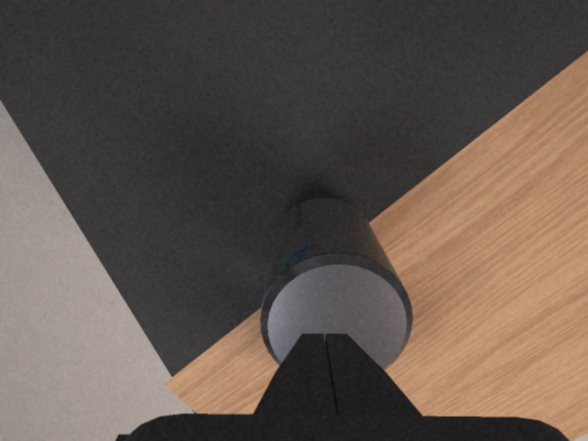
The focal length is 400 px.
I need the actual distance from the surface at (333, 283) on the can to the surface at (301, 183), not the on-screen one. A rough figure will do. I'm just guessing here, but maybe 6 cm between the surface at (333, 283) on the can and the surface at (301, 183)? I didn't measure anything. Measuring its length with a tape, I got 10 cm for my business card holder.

11 cm

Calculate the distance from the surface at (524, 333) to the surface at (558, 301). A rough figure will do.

3 cm

